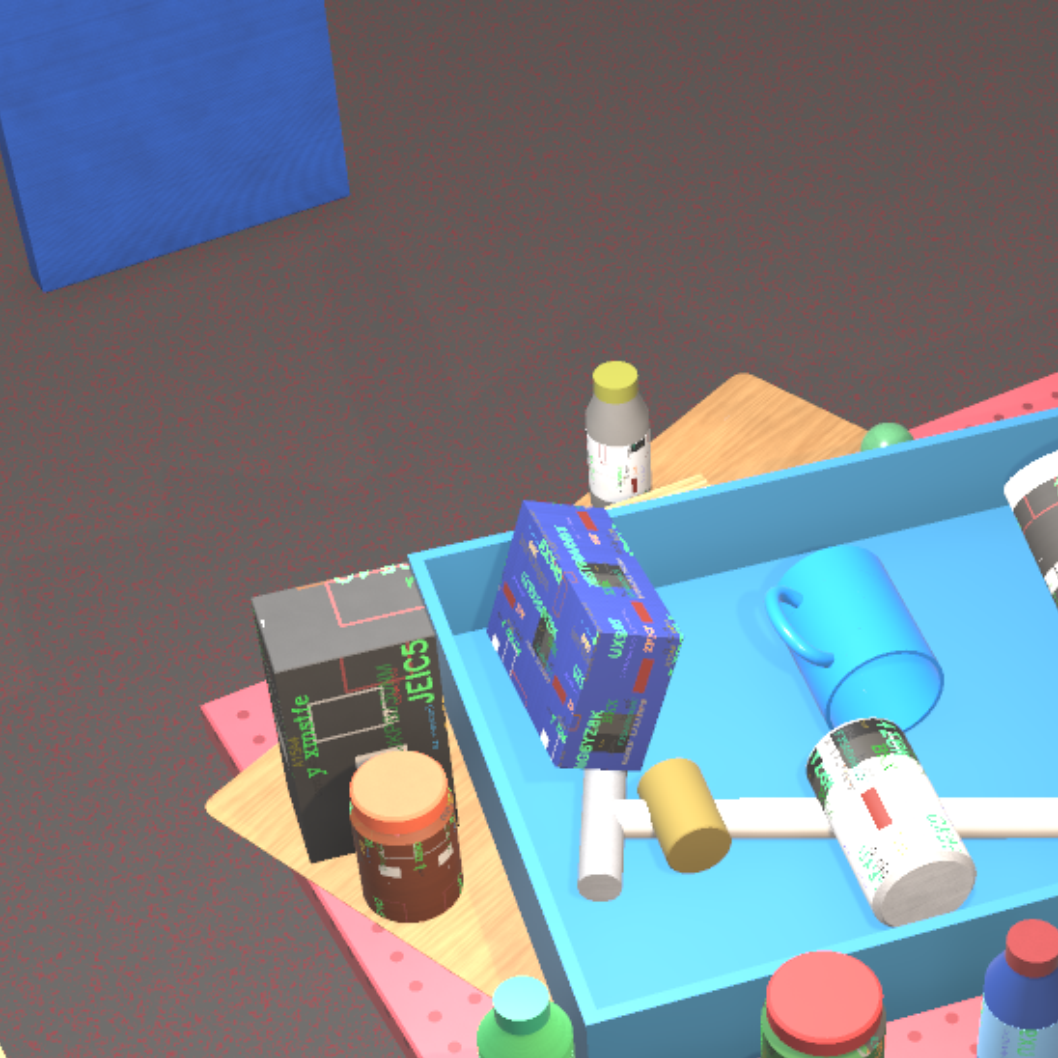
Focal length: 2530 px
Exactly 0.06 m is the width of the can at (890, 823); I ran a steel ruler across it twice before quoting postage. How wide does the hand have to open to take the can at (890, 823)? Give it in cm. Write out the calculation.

Physical size: about 6.0 cm (from the question)
No estimate is needed, so the answer is 6.0 cm.
